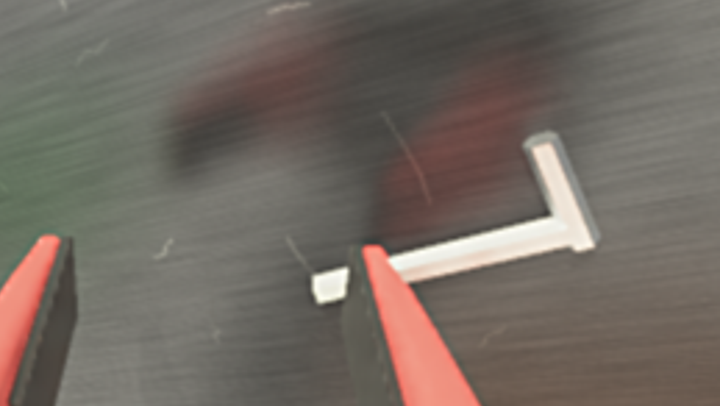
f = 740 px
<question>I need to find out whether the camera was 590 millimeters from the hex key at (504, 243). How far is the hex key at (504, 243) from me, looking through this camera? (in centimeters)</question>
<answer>approximately 12.9 centimetres</answer>
